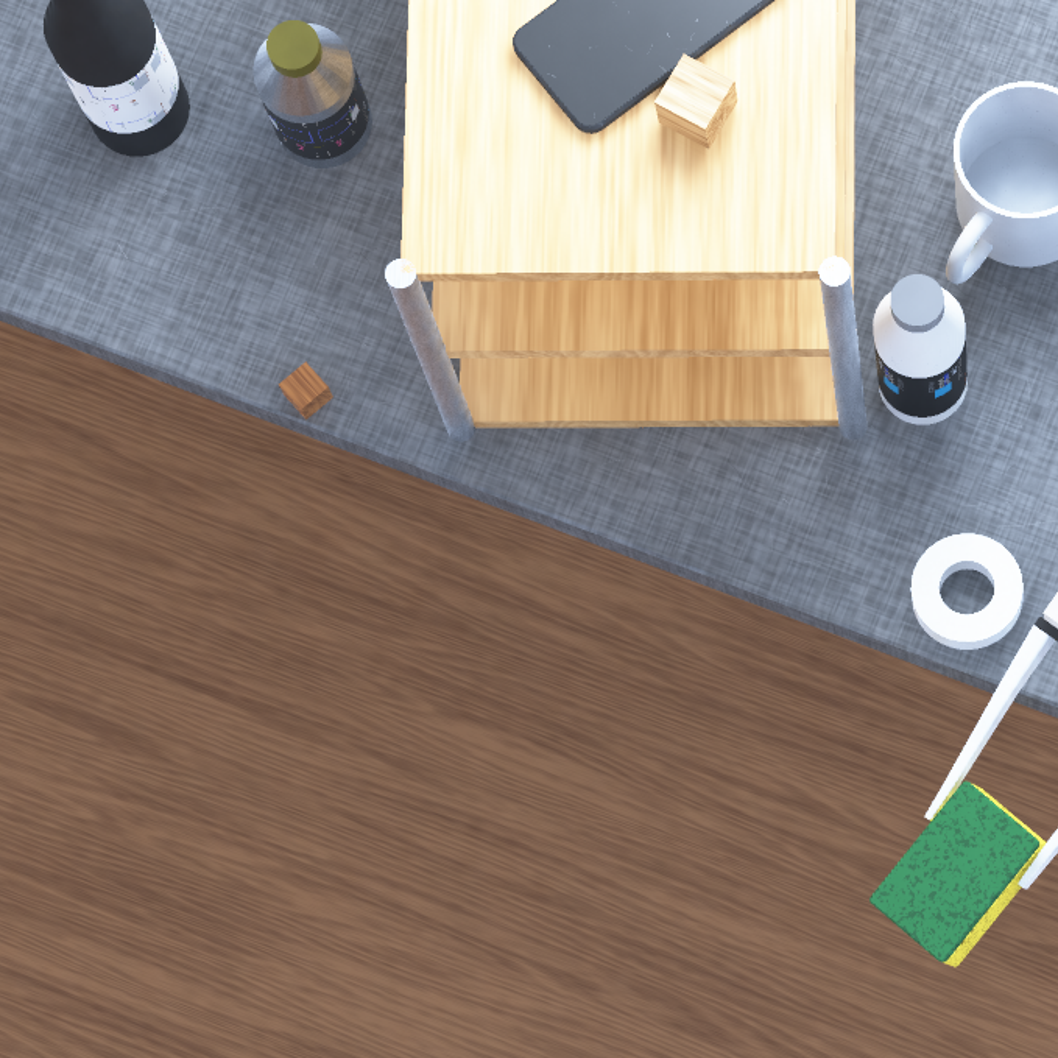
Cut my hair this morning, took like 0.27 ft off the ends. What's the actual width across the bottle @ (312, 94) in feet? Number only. 0.2
